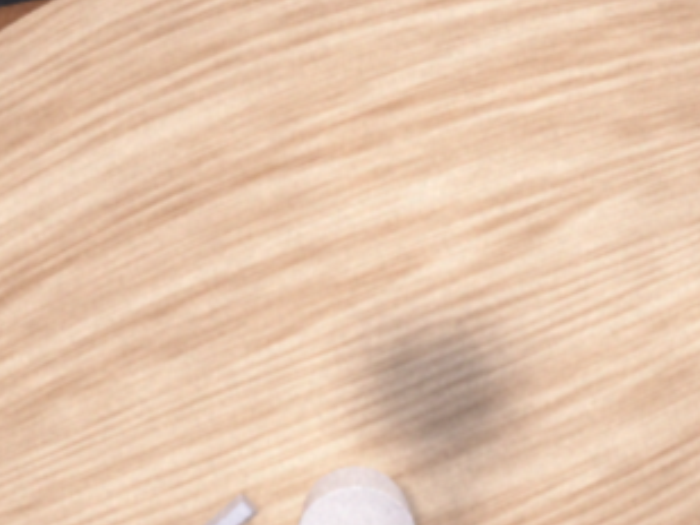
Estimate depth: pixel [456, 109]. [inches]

7.1 inches

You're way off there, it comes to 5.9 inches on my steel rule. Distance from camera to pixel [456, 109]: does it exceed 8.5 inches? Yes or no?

no

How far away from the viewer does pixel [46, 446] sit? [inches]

5.5 inches

